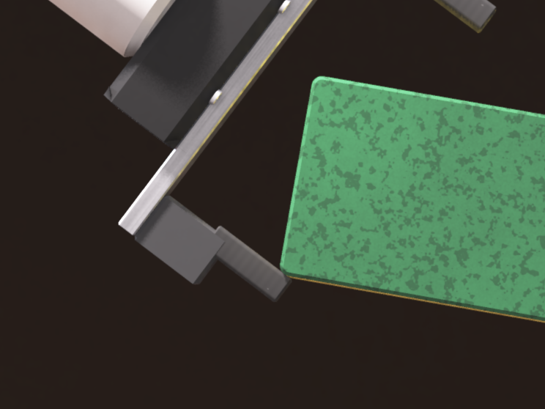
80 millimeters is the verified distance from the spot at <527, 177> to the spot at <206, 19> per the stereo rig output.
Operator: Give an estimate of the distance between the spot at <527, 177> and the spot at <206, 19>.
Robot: 80 millimeters.
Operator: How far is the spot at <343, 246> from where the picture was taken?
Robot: 805 millimeters.
